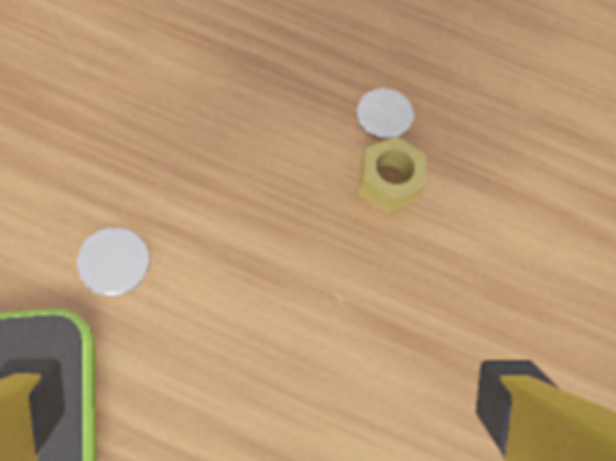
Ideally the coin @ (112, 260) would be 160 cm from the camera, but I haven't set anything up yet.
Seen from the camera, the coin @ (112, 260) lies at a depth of 19 cm.
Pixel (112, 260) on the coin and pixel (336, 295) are 7 cm apart.
